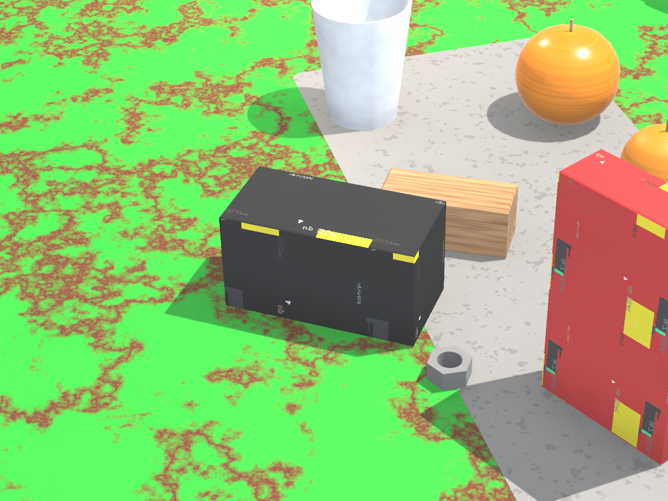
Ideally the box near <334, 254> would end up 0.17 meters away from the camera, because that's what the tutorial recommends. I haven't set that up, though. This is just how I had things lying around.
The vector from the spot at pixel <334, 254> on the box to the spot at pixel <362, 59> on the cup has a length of 0.25 meters.
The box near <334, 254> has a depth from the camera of 0.94 meters.
